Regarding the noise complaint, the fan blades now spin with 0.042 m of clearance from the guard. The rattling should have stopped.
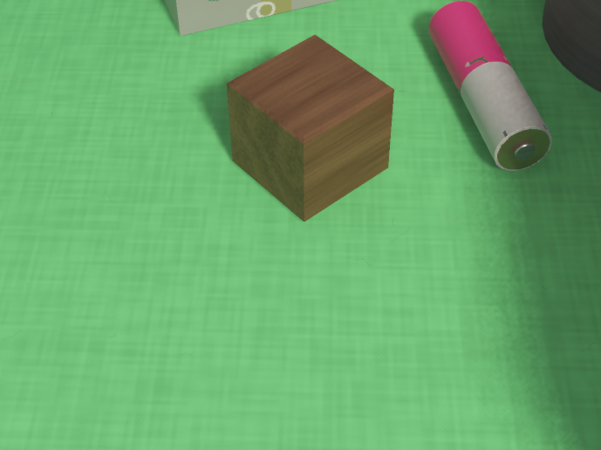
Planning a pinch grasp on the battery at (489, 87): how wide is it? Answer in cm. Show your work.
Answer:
Distance from the camera: about 32.7 cm
Endpoints: (462, 98), (514, 72)
Size in the image = sqrt((514 - 462)^2 + (98 - 72)^2) = 58 px
Focal length: about 1040 px
True size = distance from the camera * size in the image / focal length = 32.7 * 58 / 1040 = 1.8 cm
